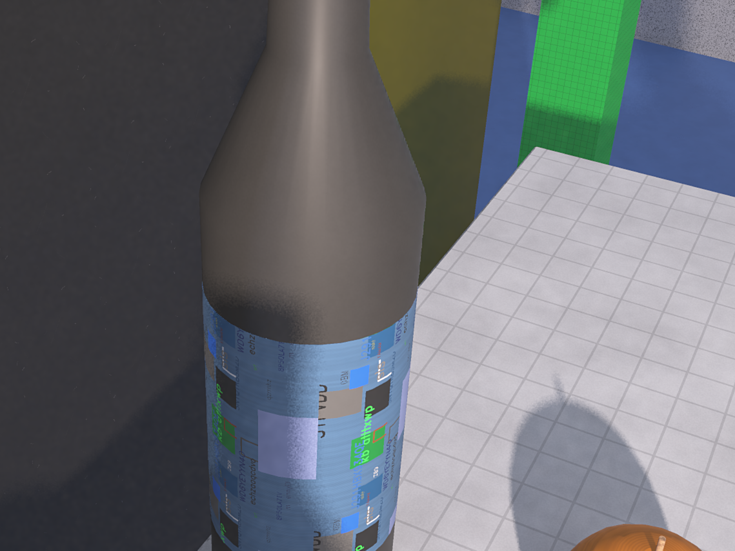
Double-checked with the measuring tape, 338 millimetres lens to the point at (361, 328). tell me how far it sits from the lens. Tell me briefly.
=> 338 millimetres from the camera.
